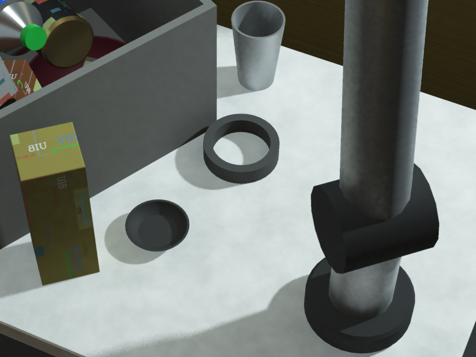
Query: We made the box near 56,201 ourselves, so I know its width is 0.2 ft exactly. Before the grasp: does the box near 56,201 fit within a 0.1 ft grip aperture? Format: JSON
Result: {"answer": false}
